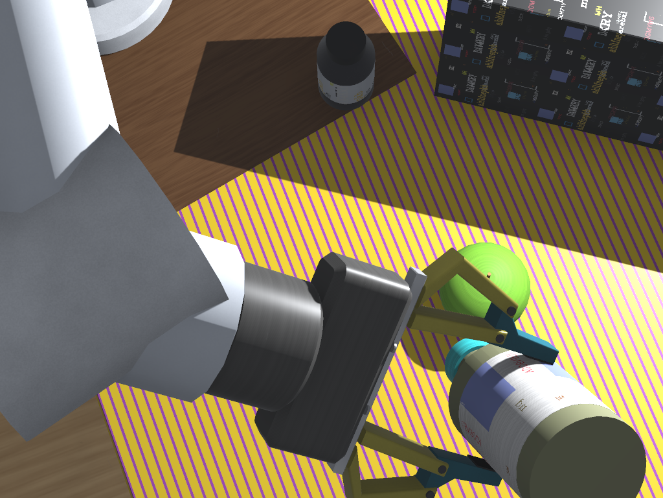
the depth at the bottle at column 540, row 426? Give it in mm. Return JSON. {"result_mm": 763}
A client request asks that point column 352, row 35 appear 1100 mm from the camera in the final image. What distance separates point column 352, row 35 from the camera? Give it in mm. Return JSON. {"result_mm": 1195}
